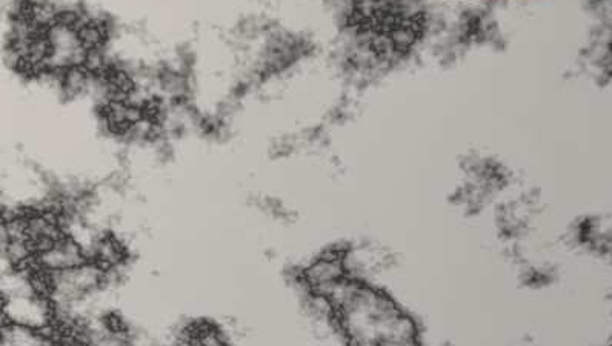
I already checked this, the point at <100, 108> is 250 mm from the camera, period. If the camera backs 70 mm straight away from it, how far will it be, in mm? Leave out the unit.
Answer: 320
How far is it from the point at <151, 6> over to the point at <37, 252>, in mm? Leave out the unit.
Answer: 93
